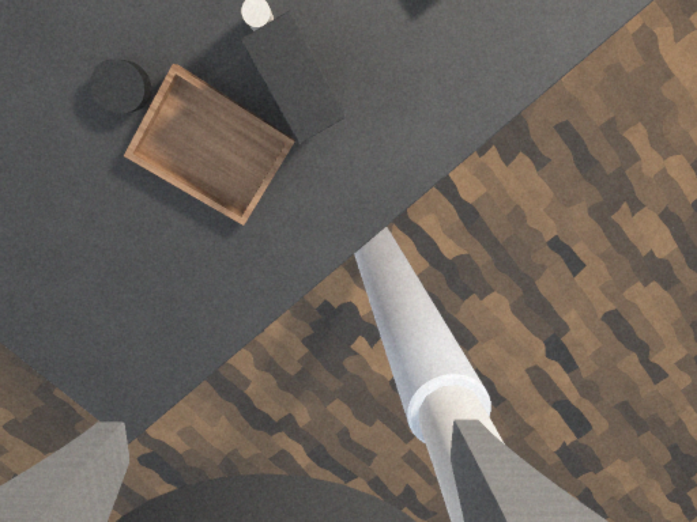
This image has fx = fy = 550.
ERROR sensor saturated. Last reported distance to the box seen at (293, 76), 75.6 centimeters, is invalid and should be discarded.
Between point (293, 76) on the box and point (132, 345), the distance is 32 centimeters.
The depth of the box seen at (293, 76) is 39 centimeters.
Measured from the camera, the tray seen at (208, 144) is 49.2 centimeters away.
